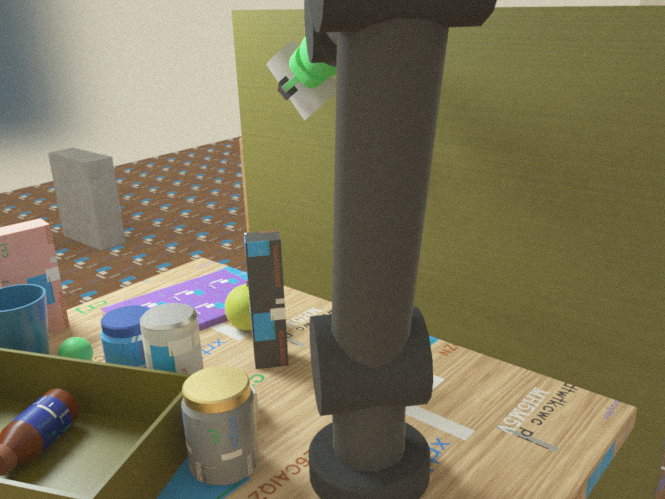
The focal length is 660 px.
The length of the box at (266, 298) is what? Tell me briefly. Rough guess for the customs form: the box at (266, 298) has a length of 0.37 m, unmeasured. Somewhere around 0.187 m.
